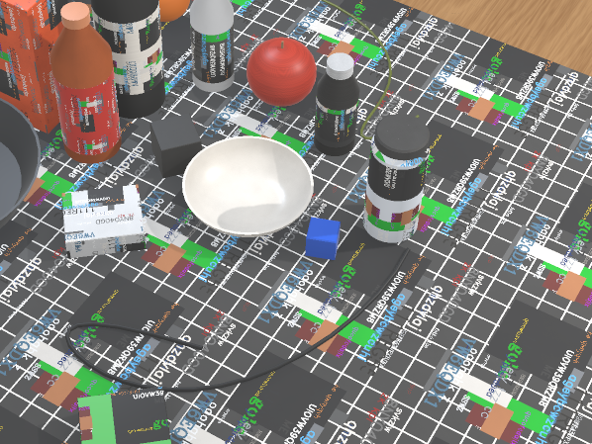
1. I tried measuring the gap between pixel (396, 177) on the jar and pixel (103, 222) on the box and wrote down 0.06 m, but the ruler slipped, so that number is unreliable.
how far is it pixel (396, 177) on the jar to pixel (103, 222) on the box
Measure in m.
0.32
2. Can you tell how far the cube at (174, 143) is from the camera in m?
1.4
